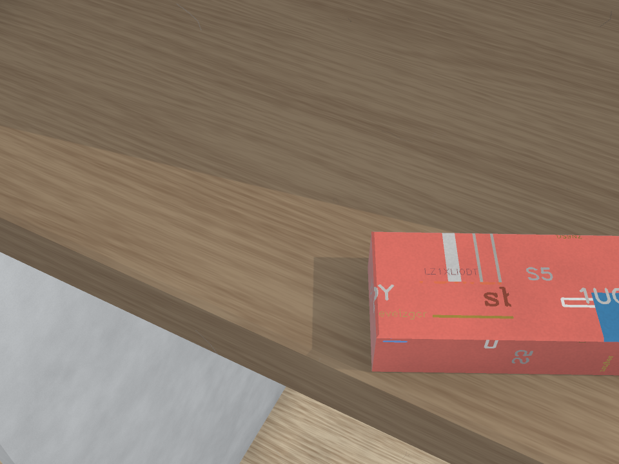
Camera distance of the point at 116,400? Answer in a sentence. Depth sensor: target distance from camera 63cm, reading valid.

The depth is 63cm.

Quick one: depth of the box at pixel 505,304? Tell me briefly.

Depth: 21cm.

